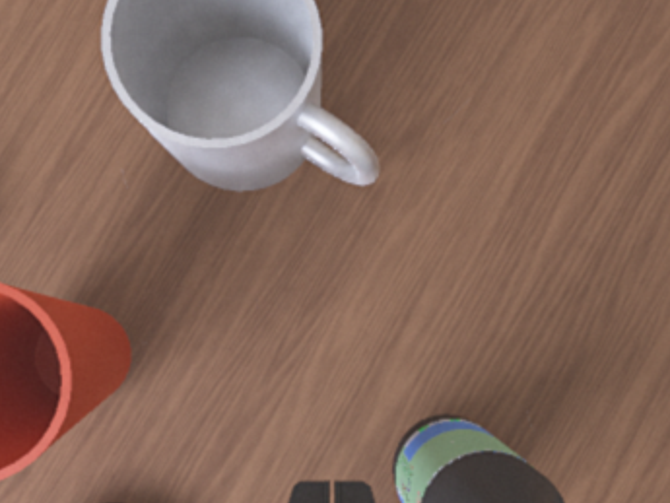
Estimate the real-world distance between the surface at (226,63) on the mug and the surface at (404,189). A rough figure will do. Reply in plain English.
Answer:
The vector from the surface at (226,63) on the mug to the surface at (404,189) has a length of 4 inches.
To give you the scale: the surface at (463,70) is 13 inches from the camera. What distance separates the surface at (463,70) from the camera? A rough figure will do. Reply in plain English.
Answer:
In camera coordinates, the surface at (463,70) has a depth of 13 inches.
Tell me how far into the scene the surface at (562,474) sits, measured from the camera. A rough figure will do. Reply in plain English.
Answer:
The scene depth at the surface at (562,474) is 12 inches.
